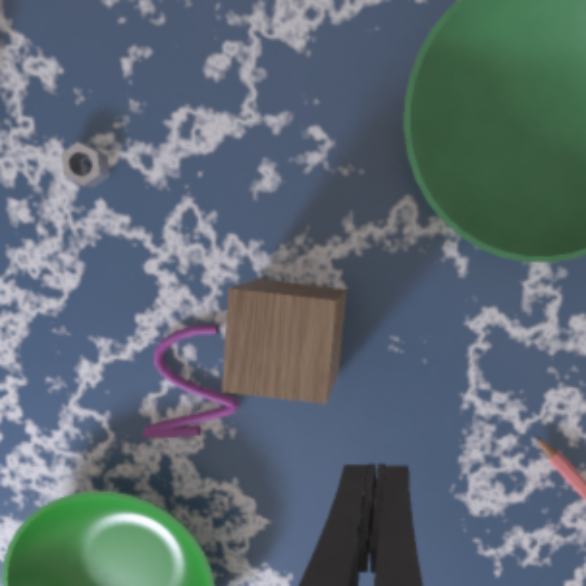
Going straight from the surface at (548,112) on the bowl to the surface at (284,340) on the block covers 18 centimeters.
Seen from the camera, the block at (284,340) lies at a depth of 25 centimeters.
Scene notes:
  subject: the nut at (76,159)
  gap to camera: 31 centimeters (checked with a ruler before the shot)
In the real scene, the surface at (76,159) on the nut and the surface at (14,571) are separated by 23 centimeters, point to point.
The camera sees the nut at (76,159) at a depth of 31 centimeters.
